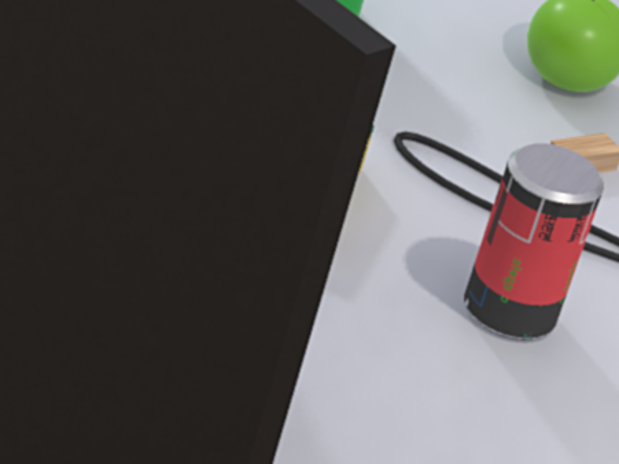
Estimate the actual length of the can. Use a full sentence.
The true length of the can, not its pixel size, is 0.13 meters.
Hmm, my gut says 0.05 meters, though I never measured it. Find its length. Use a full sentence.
The true length of the can, not its pixel size, is 0.13 meters.
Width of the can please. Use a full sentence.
The can measures 0.07 meters across.
